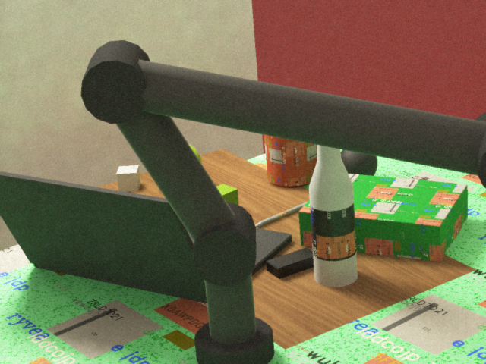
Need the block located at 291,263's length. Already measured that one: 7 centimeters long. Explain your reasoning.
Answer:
Actual span = 7.0 cm (your figure)
There's nothing to calculate: the length is 7.0 cm.
